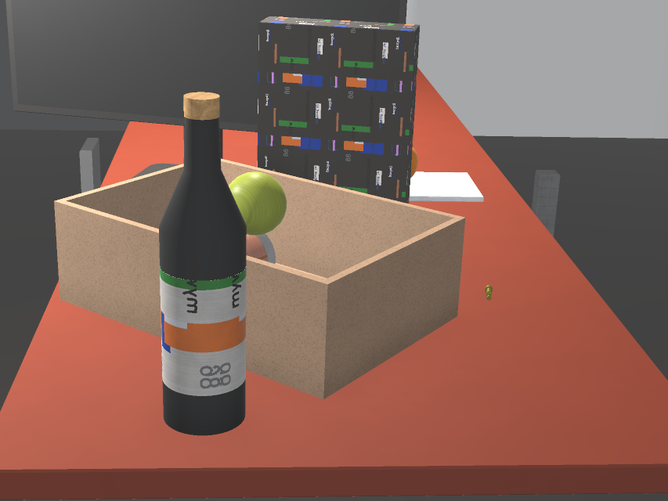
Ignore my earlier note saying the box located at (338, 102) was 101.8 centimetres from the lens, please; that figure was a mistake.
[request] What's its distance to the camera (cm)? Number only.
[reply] 130.8
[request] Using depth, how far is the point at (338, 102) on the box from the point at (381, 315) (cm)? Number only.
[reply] 33.7
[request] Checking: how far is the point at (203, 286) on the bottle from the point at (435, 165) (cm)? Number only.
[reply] 98.5
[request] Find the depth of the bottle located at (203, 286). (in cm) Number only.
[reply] 90.6
